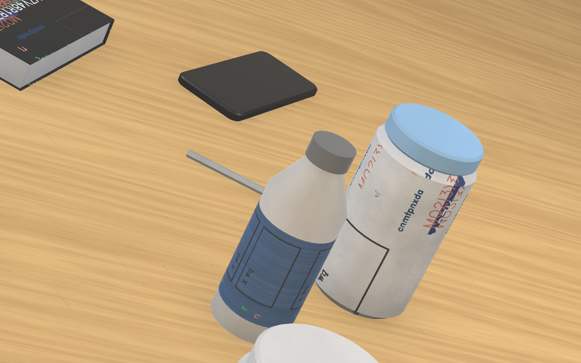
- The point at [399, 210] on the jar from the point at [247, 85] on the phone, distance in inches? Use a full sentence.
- The straight-line distance between the point at [399, 210] on the jar and the point at [247, 85] on the phone is 12.7 inches.
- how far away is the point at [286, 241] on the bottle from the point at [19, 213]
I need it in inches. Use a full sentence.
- The 3D distance between the point at [286, 241] on the bottle and the point at [19, 213] comes to 7.4 inches.
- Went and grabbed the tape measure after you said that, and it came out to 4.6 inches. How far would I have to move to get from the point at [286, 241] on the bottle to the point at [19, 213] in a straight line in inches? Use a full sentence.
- A string stretched from the point at [286, 241] on the bottle to the point at [19, 213] would measure 4.6 inches.
